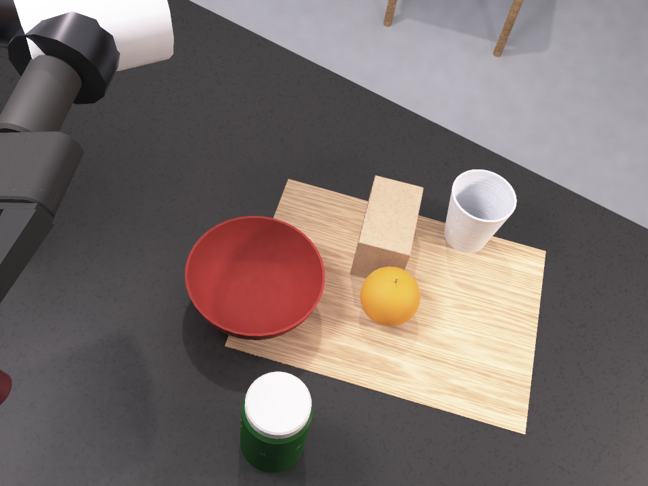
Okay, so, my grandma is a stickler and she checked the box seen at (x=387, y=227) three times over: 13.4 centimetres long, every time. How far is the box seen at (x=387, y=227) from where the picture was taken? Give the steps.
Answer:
Real size: about 13.4 cm (from the question)
Endpoints: (379, 268), (400, 181)
Size in pixels = sqrt((400 - 379)^2 + (268 - 181)^2) = 89 px
Focal length: about 740 px
Depth = focal length * real size / size in pixels = 740 * 13.4 / 89 = 111.4 cm
